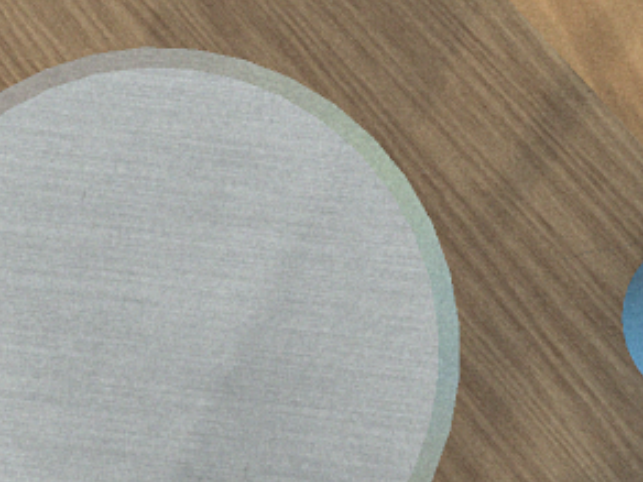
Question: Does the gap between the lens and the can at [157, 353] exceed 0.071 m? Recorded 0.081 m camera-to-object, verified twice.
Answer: yes

